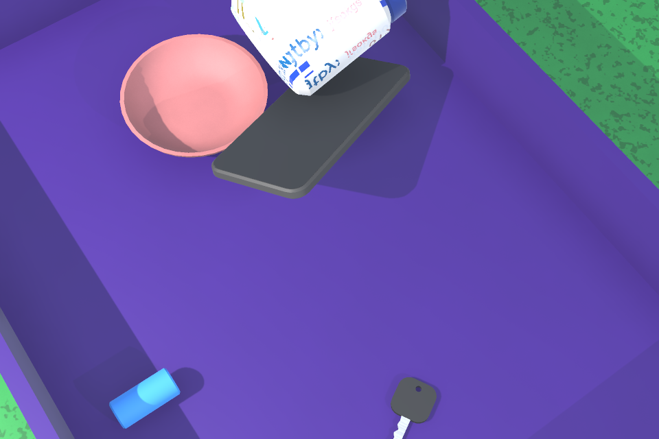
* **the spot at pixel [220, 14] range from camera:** 0.714m.
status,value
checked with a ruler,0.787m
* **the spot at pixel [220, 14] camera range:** 0.787m.
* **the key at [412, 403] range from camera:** 0.628m.
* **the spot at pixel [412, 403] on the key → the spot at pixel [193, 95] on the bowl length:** 0.316m.
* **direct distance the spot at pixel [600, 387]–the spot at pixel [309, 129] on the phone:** 0.288m.
